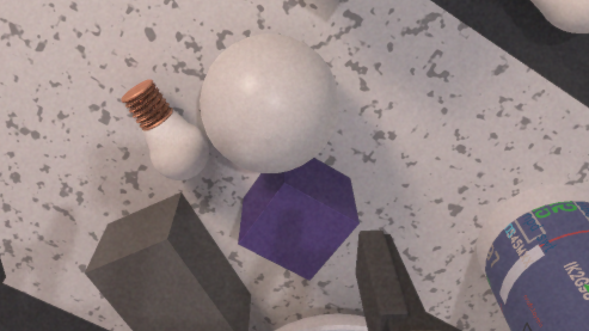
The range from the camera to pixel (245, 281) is 31.2 cm.
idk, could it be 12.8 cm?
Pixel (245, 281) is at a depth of 31.2 cm.
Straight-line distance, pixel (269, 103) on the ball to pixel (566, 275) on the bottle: 14.1 cm.
